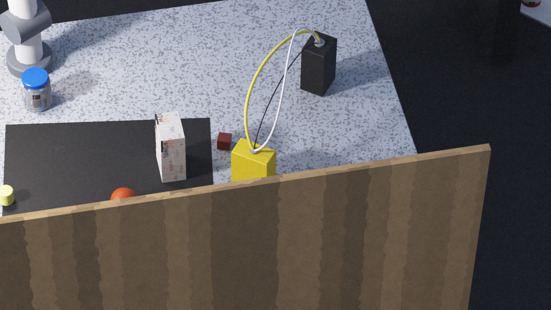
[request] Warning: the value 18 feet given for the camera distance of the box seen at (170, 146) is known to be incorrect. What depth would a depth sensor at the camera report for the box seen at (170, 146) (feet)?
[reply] 16.4 feet.
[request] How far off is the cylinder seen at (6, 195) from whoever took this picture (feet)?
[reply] 16.4 feet.
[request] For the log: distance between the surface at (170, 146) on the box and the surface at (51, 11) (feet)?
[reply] 5.9 feet.
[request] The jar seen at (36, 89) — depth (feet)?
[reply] 17 feet.
